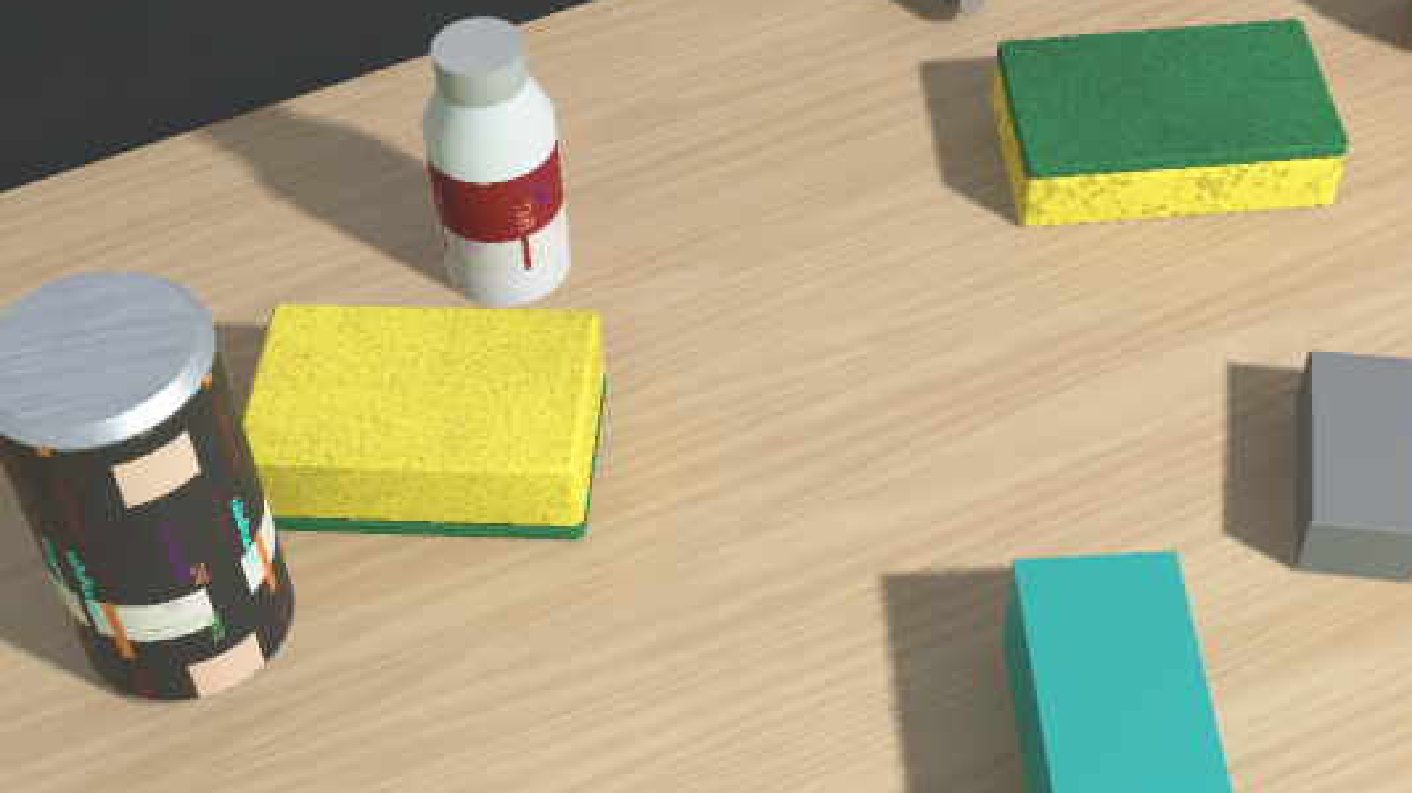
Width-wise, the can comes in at 6.4 centimetres.
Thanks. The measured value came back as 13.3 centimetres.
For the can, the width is 13.3 centimetres.
